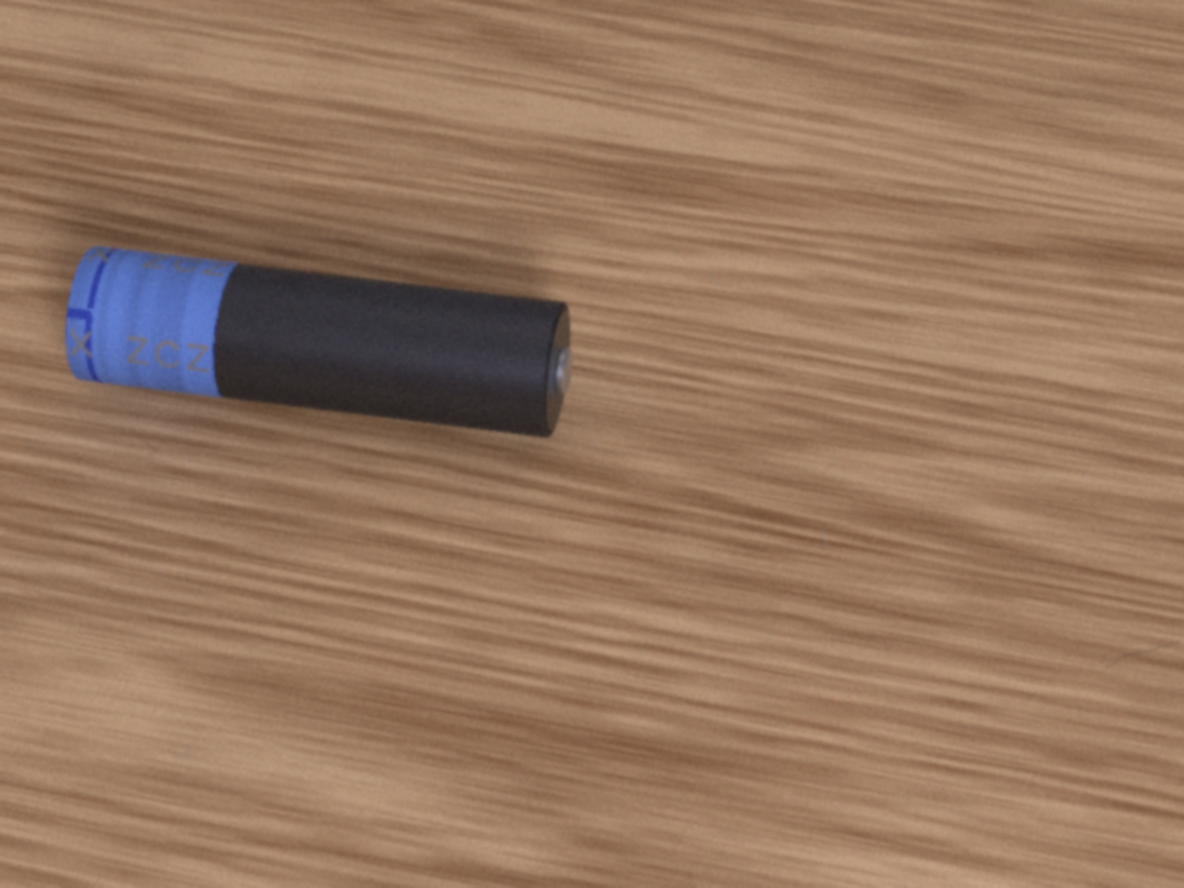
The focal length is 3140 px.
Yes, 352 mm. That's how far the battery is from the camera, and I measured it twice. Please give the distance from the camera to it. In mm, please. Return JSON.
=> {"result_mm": 352}
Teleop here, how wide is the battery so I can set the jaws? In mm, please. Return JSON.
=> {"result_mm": 15}
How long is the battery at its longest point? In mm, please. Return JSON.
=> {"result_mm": 57}
